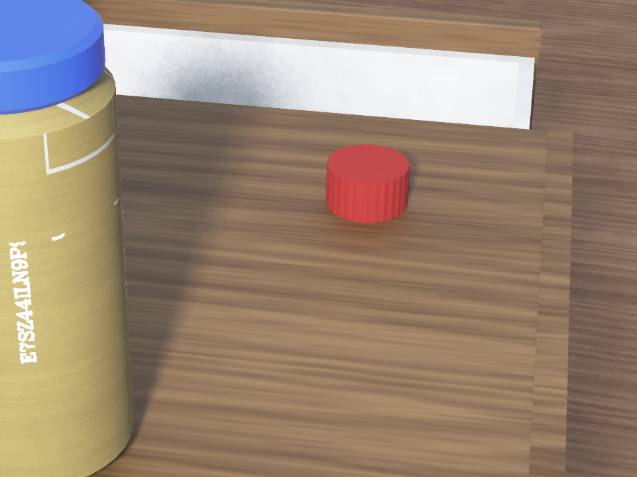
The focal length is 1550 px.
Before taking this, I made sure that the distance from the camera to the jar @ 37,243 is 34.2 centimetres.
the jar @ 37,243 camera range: 34.2 centimetres
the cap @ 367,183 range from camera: 49.2 centimetres
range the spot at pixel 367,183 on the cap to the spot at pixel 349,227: 1.6 centimetres
